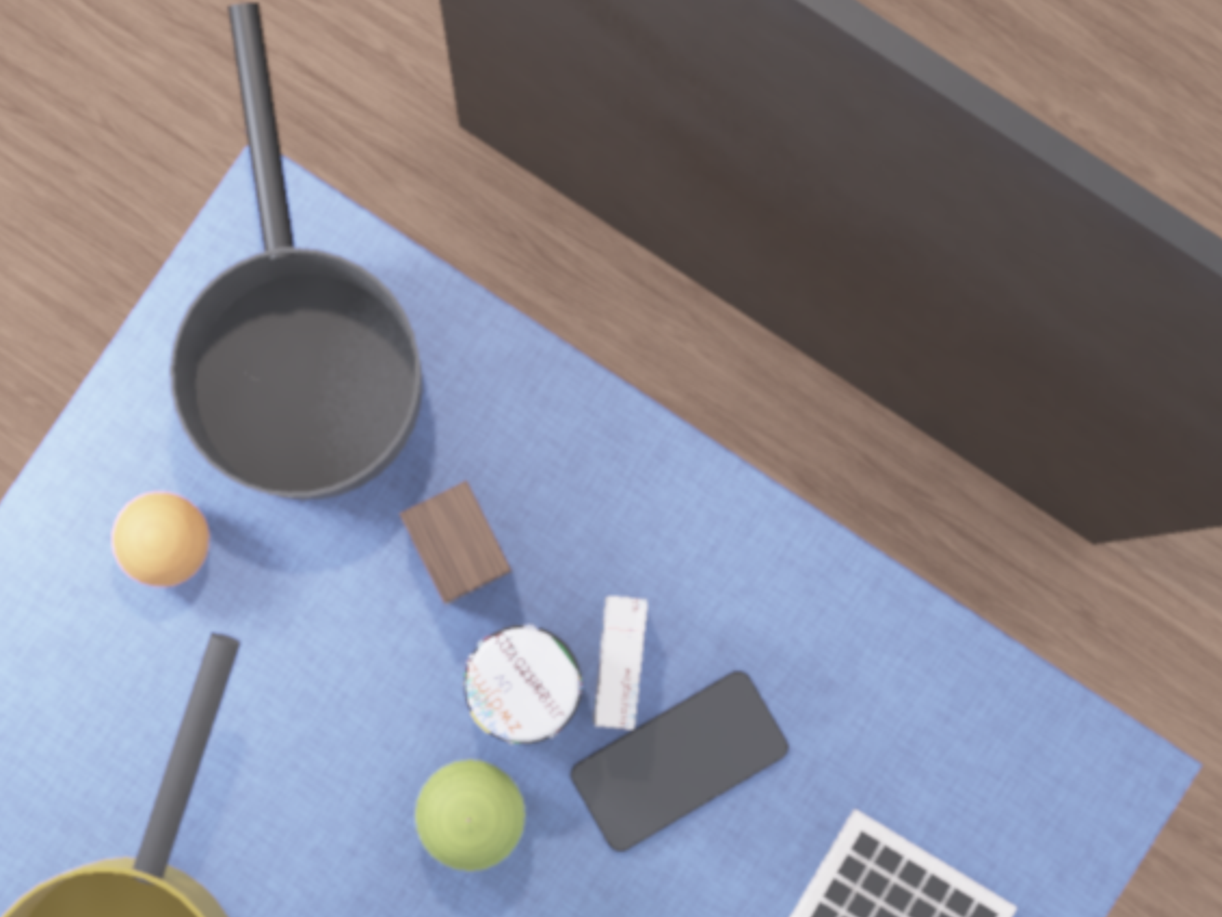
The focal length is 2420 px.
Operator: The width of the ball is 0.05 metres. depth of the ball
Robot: 1.31 metres
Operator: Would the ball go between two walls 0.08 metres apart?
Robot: yes
